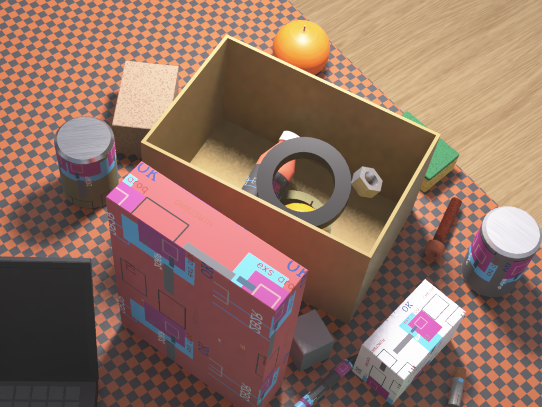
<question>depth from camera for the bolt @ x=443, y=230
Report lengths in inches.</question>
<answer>49.2</answer>
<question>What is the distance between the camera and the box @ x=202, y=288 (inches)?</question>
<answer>36.8</answer>
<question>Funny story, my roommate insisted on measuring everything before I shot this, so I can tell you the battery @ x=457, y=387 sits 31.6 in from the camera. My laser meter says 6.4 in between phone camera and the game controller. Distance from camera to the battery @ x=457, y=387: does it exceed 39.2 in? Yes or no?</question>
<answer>no</answer>
